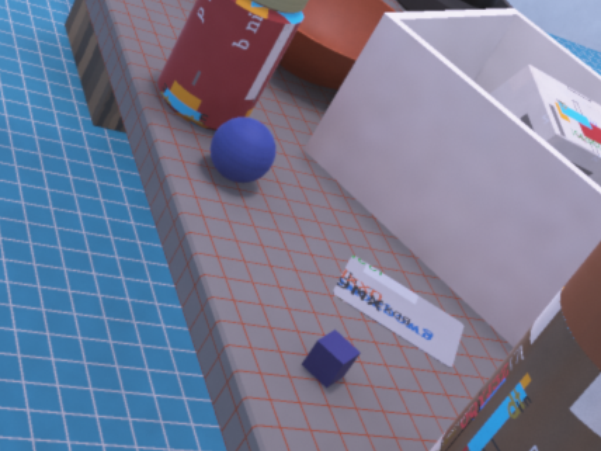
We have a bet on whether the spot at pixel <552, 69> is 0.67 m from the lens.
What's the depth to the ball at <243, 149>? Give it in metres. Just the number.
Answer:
0.695
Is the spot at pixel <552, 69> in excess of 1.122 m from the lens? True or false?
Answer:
False
